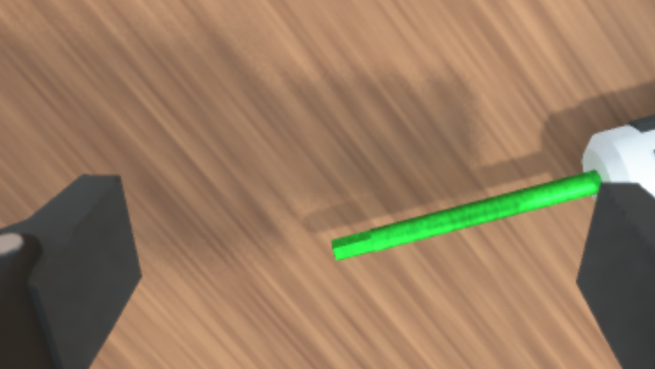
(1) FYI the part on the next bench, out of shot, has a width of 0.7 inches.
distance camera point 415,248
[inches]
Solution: 5.8 inches
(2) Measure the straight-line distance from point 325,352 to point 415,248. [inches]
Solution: 1.6 inches
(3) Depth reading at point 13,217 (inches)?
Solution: 5.9 inches
